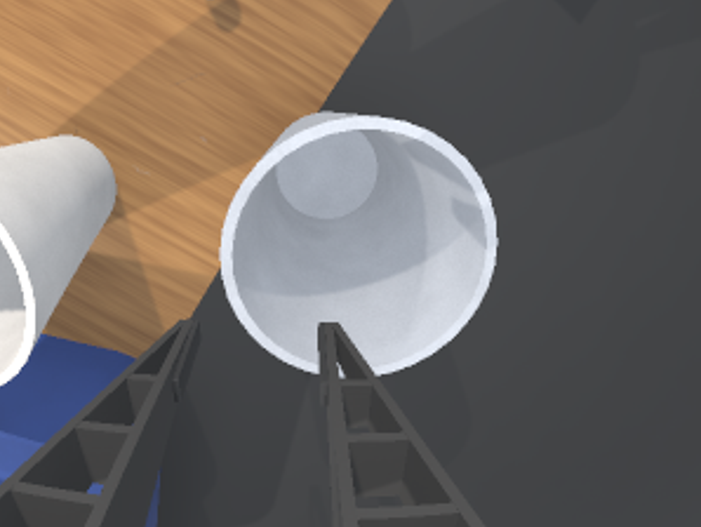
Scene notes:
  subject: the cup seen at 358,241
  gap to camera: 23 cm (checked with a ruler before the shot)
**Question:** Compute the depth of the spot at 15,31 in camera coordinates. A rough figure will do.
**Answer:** 20 cm.

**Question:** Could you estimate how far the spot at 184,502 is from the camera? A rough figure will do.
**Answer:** 33 cm.

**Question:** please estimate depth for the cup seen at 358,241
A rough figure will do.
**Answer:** 23 cm.

